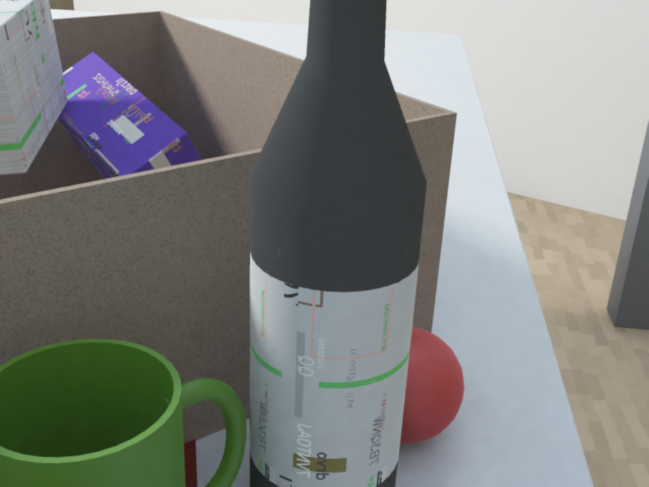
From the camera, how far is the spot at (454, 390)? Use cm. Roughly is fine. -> 45 cm
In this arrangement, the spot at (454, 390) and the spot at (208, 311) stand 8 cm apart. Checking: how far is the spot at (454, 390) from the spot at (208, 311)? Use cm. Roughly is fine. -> 8 cm
